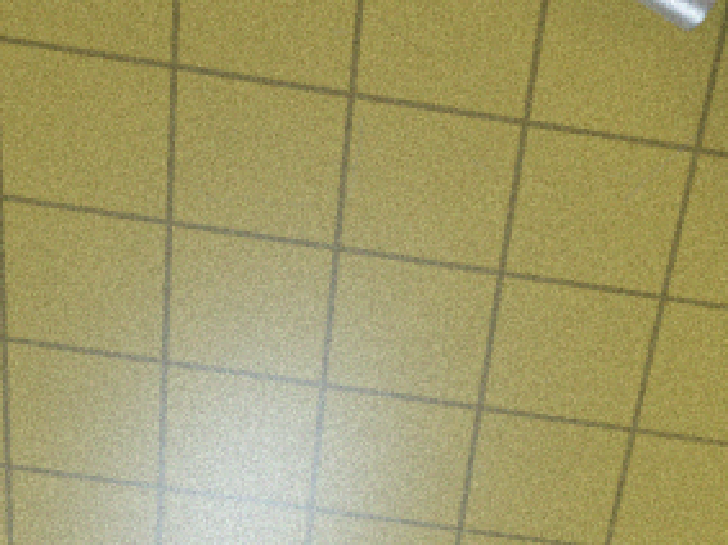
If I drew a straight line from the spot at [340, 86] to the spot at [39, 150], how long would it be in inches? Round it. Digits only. 3
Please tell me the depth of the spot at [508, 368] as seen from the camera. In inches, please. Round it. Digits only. 14
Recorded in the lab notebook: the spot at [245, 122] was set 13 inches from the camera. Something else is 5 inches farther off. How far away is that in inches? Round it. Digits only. 18
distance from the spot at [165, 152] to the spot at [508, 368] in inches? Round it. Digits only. 4
